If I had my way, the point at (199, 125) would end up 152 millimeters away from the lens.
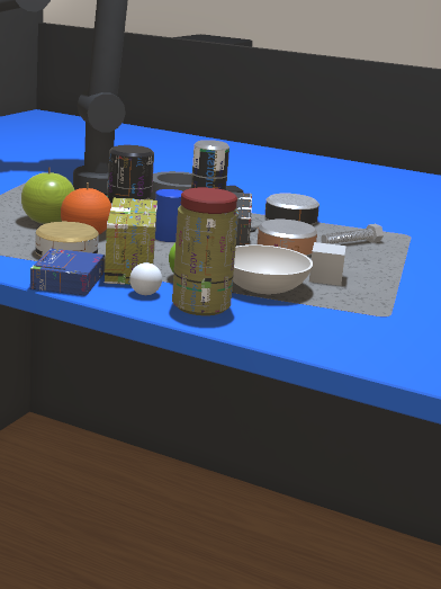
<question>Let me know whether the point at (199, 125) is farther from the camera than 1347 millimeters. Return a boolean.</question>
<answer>true</answer>
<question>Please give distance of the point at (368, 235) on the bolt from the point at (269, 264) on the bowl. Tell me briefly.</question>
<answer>Around 241 millimeters.</answer>
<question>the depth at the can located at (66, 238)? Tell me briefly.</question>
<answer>Around 1289 millimeters.</answer>
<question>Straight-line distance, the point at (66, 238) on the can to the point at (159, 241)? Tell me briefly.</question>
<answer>Looks like 175 millimeters.</answer>
